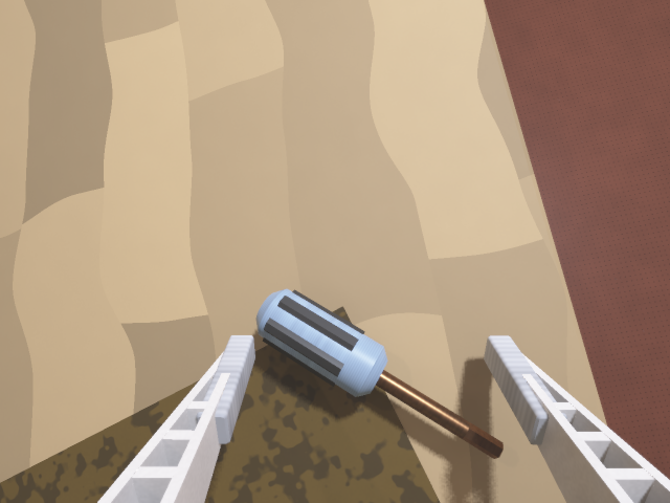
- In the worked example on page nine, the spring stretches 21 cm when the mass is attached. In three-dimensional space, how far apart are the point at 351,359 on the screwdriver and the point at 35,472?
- Between the point at 351,359 on the screwdriver and the point at 35,472, the distance is 12 cm.
